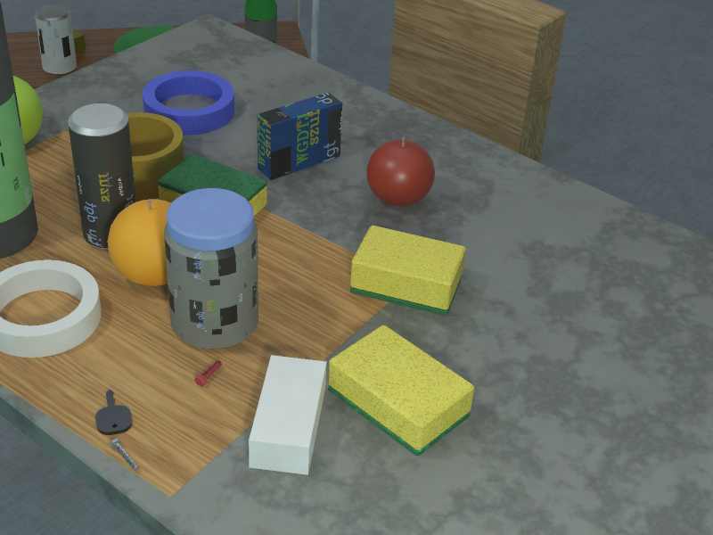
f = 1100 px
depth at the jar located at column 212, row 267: 883mm
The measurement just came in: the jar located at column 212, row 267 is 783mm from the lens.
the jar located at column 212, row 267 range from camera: 783mm
